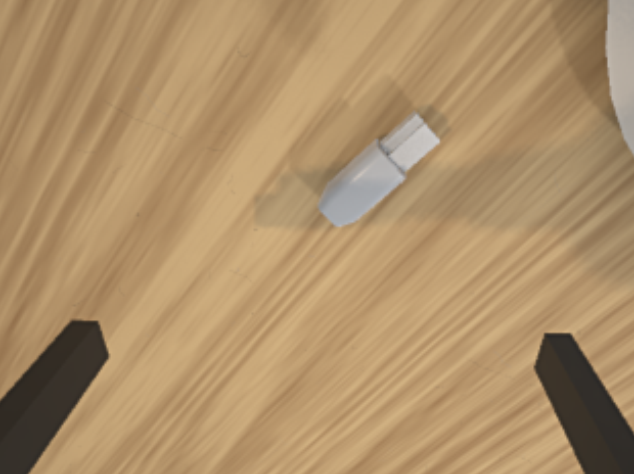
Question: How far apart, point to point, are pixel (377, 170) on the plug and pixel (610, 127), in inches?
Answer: about 3.2 inches

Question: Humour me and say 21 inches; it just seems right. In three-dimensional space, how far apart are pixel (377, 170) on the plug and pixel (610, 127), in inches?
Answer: about 3.2 inches

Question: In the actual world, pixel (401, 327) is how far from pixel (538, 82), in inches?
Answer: about 4.1 inches

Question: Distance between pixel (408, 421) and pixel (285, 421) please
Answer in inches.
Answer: about 2.3 inches

